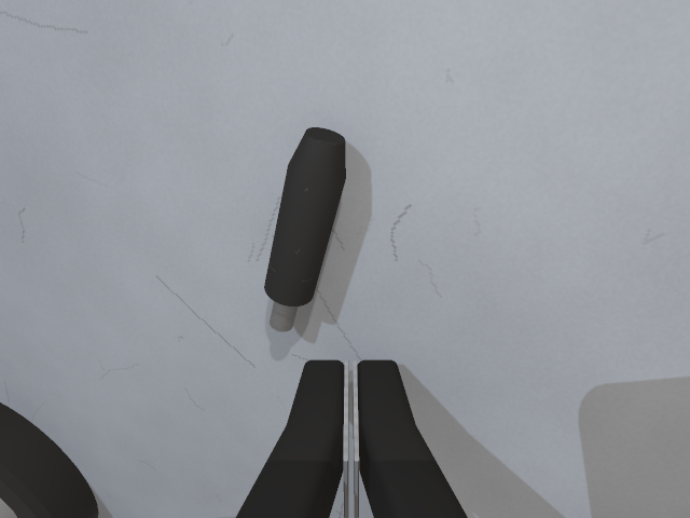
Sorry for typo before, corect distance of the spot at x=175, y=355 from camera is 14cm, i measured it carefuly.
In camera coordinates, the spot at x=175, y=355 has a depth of 14cm.
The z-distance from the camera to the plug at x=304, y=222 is 8.8cm.
